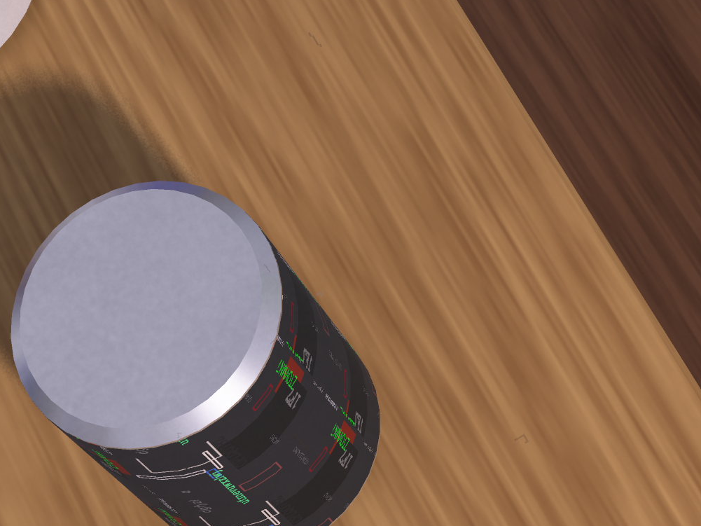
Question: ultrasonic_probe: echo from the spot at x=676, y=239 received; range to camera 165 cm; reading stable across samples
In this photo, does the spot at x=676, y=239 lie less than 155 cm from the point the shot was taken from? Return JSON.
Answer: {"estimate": false}

